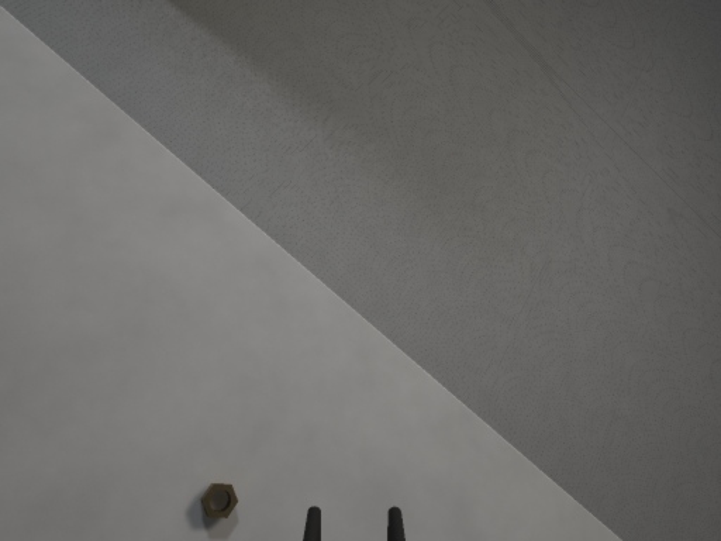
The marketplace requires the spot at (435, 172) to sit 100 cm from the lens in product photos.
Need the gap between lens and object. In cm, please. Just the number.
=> 157.4
